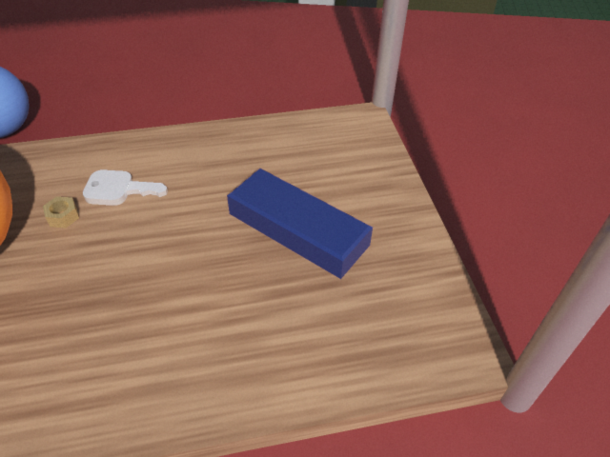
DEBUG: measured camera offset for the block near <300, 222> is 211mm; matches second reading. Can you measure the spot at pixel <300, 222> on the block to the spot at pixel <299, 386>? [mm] 63
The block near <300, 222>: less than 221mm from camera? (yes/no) Yes
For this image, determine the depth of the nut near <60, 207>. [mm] 230
